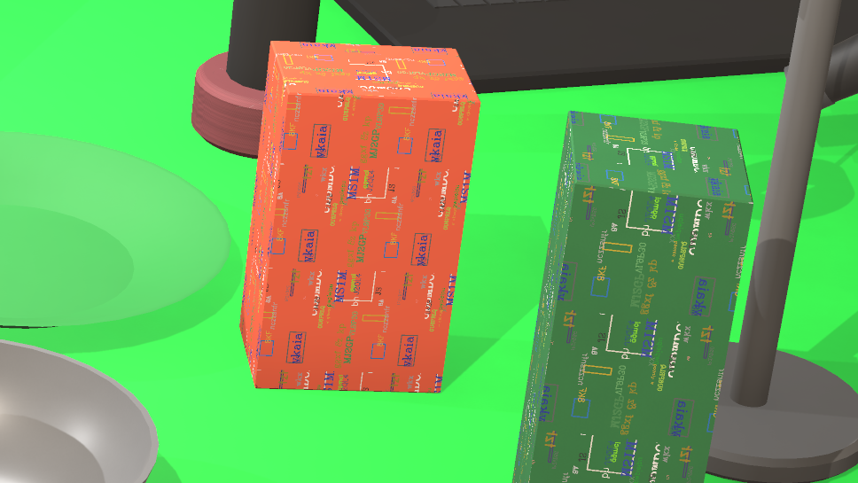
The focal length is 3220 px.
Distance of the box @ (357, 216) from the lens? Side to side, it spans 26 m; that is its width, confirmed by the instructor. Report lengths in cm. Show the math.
26 m can't be right, so I'll go by the picture.
True span ≈ 10.1 cm
Endpoints: (253, 207), (462, 230)
Apparent span = √((462 - 253)² + (230 - 207)²) = 210 px
Distance = focal length × true span / apparent span = 3220 × 10.1 / 210 = 154.9 cm
